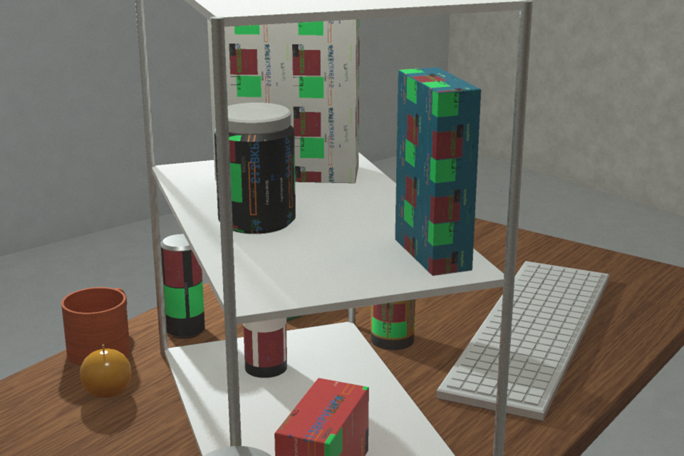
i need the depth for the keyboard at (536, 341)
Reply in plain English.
Looks like 1.347 metres.
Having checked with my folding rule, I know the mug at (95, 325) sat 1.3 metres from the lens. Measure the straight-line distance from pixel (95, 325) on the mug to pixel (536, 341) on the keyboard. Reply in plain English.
I get 0.567 metres.
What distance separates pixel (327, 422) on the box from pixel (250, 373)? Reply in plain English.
0.271 metres
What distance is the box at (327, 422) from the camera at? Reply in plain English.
It's 1.032 metres away.
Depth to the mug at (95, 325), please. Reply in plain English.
Using the given value, 1.3 metres.
